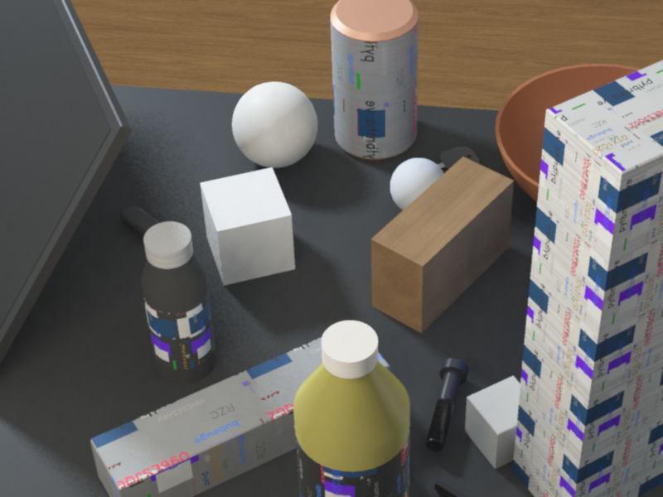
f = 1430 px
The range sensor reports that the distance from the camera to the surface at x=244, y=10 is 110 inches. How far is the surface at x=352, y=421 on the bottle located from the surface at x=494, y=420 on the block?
roughly 6.2 inches
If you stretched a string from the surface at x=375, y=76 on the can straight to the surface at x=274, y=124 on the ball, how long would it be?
roughly 3.3 inches
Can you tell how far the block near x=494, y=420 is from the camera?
roughly 35.1 inches
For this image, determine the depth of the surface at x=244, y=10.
110 inches
